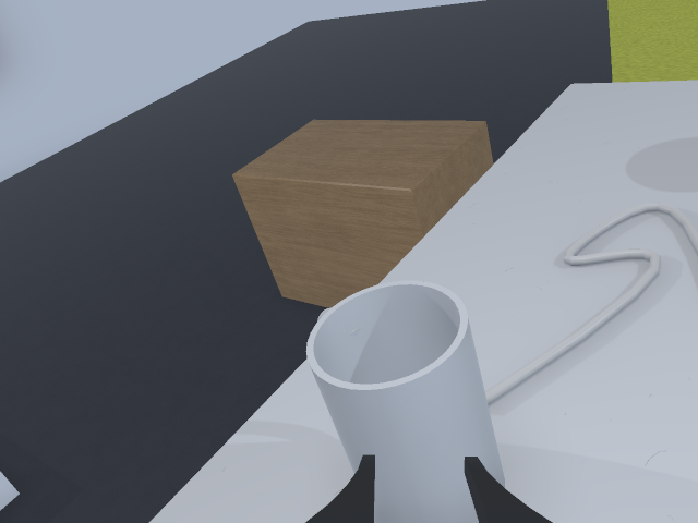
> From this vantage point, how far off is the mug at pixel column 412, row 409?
approximately 9.2 in
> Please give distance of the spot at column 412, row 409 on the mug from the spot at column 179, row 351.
approximately 77.7 in
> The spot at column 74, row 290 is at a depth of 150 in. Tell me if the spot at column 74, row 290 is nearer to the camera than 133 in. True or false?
false
